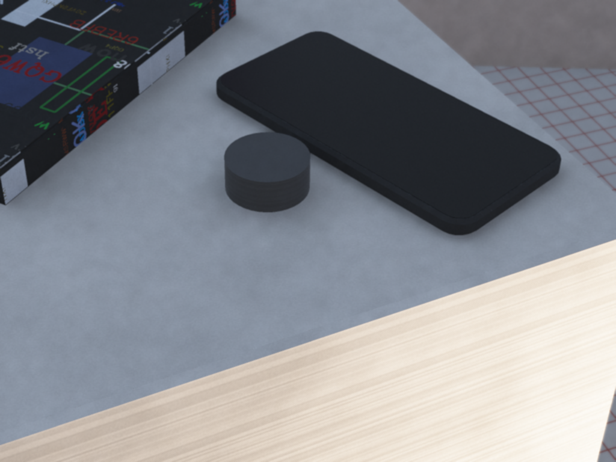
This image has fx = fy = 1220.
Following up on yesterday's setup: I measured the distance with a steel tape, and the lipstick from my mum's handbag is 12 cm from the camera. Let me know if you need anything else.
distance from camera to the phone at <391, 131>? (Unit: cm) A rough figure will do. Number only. 52
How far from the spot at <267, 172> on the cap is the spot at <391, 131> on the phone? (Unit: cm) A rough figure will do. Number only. 7
